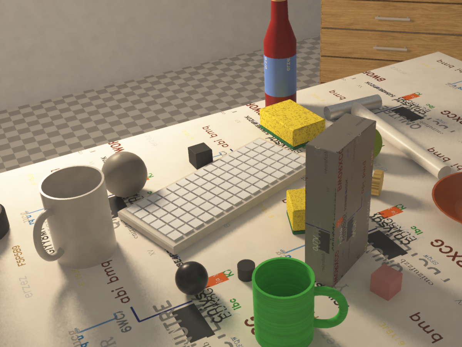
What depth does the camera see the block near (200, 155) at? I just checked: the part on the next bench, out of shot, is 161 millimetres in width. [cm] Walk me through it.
True span ~ 4.1 cm
Opposite edges: (189, 159), (212, 152)
Span in pixels = sqrt((212 - 189)**2 + (159 - 152)**2) = 24 px
Focal length ~ 630 px
Depth = focal length * true span / span in pixels = 630 * 4.1 / 24 = 107.6 cm
